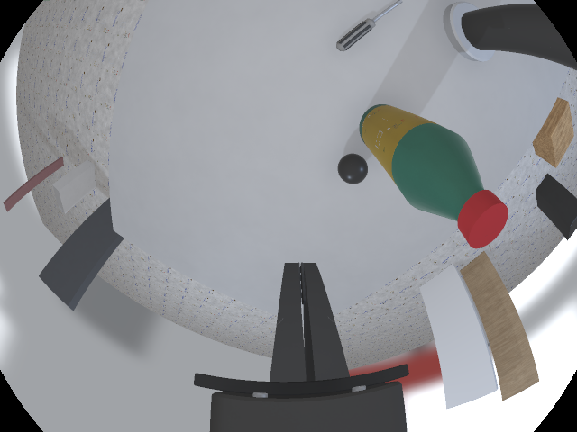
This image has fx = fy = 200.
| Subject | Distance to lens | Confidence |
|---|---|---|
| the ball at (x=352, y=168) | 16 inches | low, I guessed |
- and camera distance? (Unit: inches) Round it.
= 9
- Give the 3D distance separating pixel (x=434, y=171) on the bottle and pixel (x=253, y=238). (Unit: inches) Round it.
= 12
